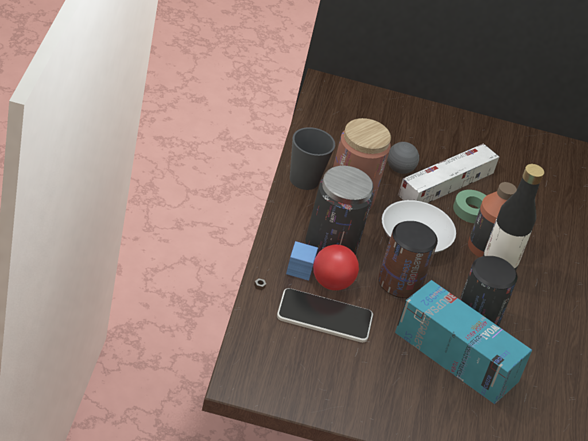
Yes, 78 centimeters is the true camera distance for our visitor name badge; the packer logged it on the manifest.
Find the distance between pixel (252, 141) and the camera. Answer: ~414 centimeters.
